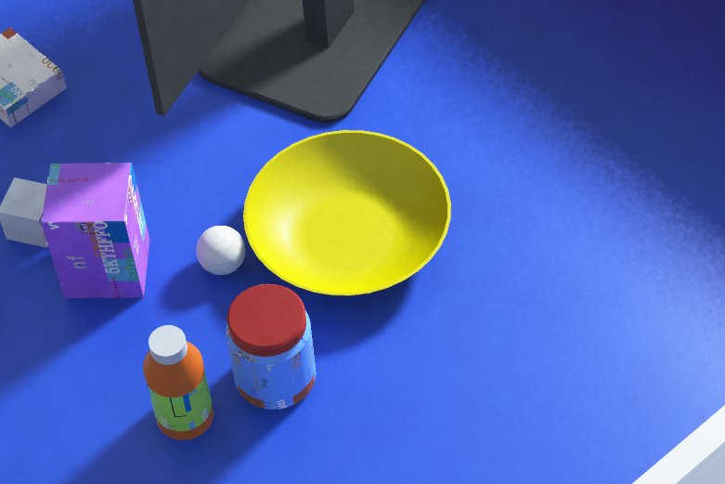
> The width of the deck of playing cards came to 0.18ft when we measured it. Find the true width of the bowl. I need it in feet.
0.6ft
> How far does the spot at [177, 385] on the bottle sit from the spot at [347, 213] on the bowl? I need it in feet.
0.9ft
